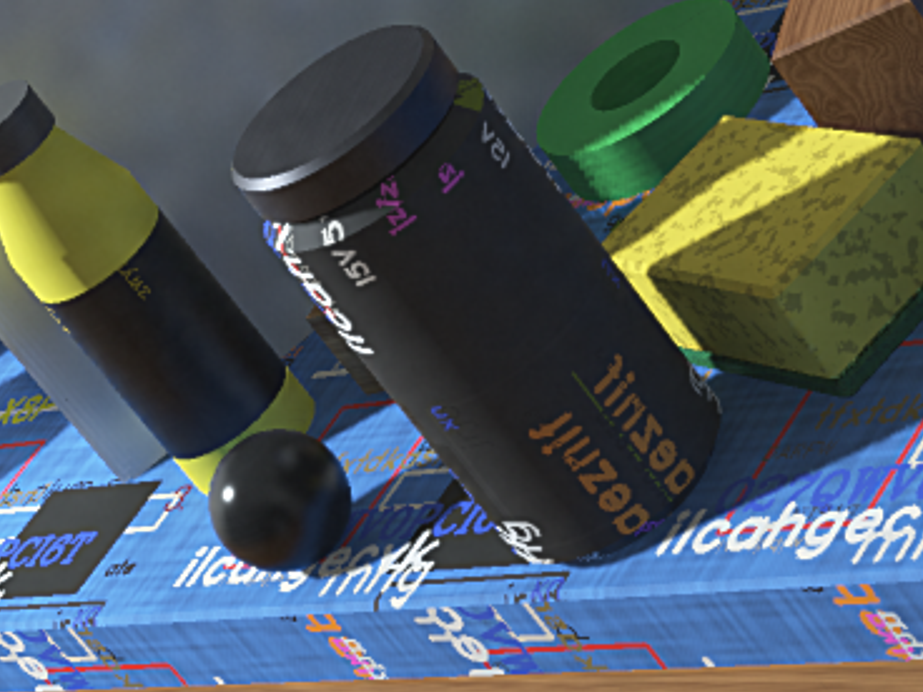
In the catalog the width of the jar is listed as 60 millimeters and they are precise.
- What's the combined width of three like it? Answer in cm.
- 18 centimetres.
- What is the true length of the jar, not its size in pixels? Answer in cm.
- Roughly 13.5 centimetres.
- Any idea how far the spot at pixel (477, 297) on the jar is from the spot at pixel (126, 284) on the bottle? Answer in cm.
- Roughly 18.2 centimetres.
